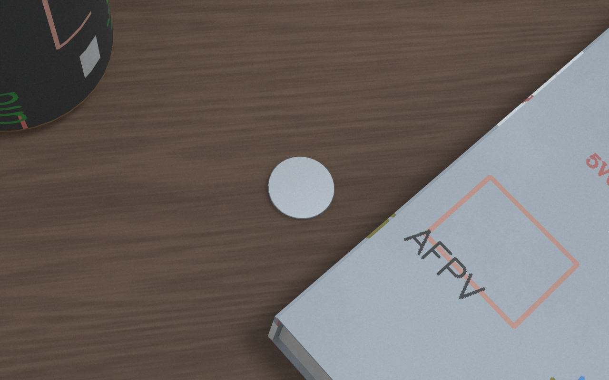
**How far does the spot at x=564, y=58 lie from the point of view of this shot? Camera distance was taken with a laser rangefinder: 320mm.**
320mm

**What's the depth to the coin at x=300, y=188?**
288mm

